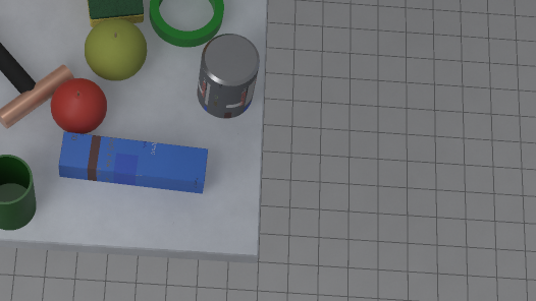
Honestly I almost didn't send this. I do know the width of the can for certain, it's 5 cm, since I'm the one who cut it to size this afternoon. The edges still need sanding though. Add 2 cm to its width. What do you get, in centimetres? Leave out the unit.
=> 7
